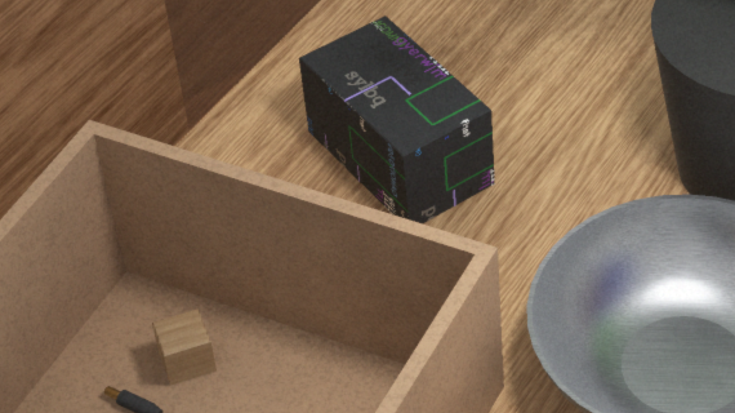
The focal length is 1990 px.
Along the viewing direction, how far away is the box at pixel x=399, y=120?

~1.23 m.

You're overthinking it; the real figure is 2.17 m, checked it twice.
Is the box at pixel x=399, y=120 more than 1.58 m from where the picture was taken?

Yes.

